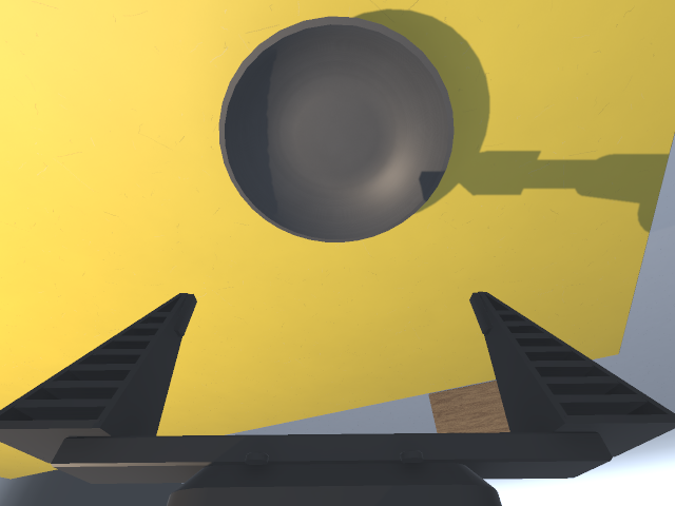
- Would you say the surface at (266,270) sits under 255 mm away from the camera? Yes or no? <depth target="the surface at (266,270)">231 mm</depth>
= Yes.
